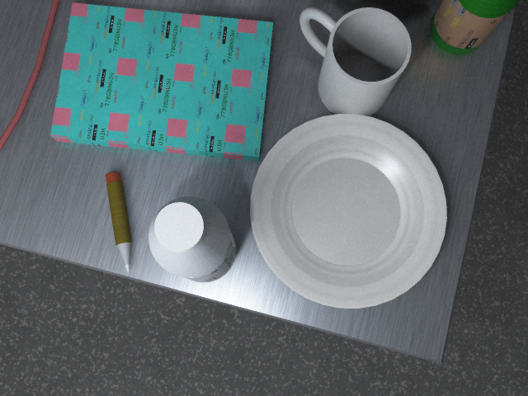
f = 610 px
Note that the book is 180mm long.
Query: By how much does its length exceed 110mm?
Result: 70mm
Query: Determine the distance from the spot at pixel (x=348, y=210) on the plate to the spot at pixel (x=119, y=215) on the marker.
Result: 196mm
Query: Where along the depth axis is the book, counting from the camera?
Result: 528mm
